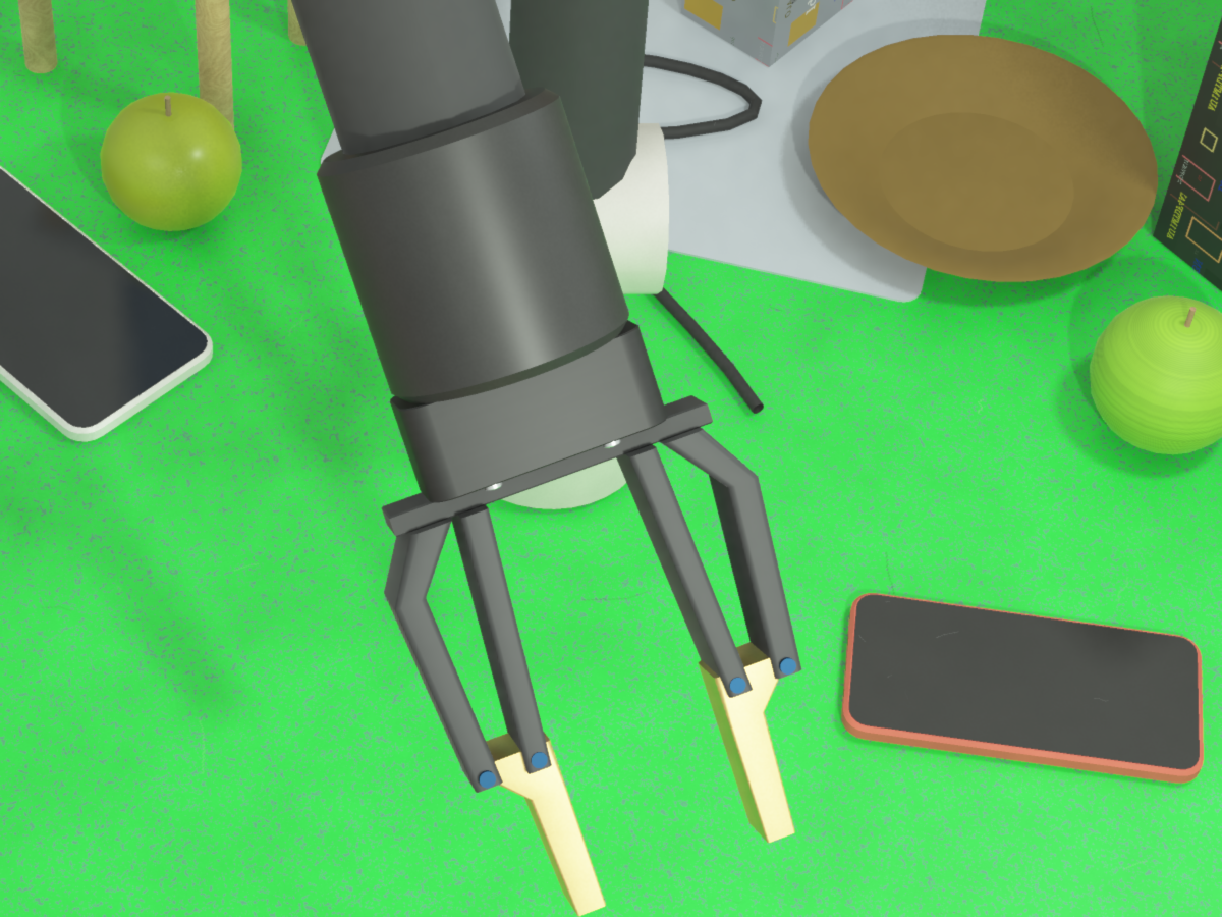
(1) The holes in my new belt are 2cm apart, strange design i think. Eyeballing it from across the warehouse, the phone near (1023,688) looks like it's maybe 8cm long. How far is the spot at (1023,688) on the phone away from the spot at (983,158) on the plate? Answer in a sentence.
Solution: I'd say 30.2cm.
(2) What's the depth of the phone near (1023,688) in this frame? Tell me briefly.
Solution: About 112.2cm.
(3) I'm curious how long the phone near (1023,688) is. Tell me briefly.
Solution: Around 14.2cm, longest side.
